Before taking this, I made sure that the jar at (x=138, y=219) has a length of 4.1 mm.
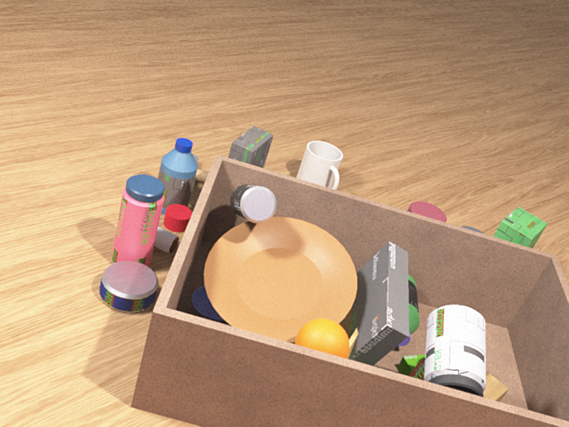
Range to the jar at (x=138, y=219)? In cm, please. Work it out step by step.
4.1 mm can't be right, so I'll go by the picture.
Actual size: about 13.8 cm
Endpoints: (131, 261), (146, 175)
Size in the image = sqrt((146 - 131)^2 + (261 - 175)^2) = 87 px
Focal length: about 690 px
Depth = focal length * actual size / size in the image = 690 * 13.8 / 87 = 109.4 cm
